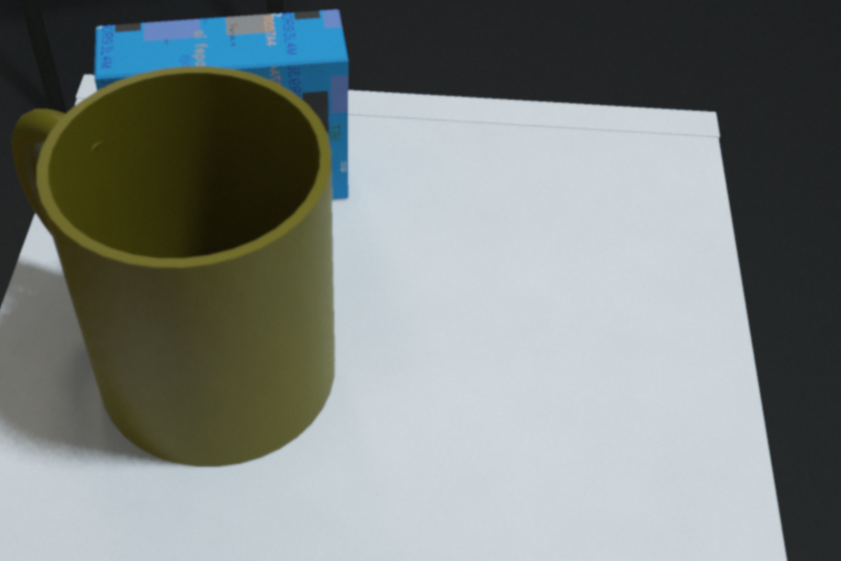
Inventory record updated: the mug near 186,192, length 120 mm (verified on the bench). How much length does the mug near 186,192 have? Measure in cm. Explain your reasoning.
True size ~ 12.0 cm (from the question)
There's nothing to calculate: the length is 12.0 cm.
